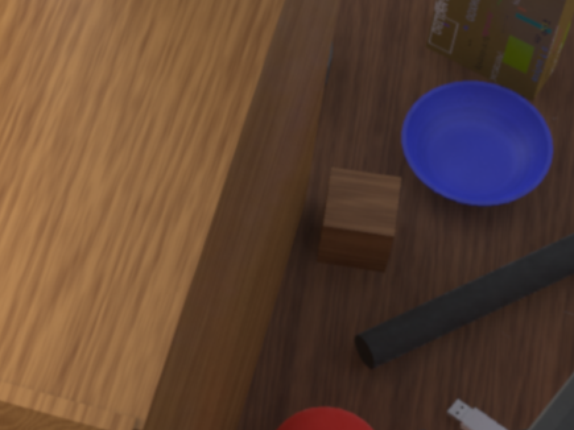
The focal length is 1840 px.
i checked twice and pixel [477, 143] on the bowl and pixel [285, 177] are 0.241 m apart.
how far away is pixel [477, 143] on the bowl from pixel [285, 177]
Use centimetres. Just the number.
24.1
